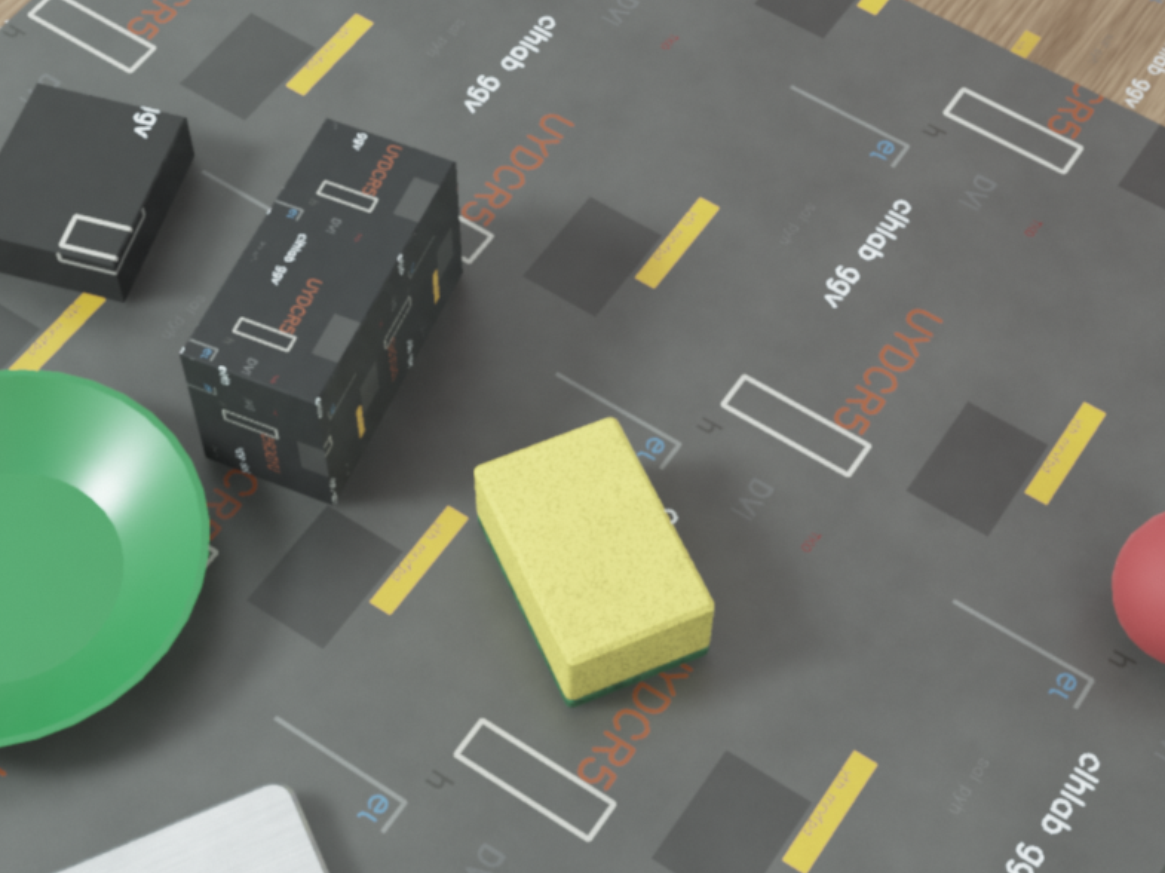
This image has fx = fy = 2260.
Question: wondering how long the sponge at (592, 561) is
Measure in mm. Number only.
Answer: 96

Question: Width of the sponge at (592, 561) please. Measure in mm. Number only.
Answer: 64

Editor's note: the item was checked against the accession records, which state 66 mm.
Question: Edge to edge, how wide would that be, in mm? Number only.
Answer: 66

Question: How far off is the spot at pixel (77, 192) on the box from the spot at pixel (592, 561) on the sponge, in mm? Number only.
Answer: 285

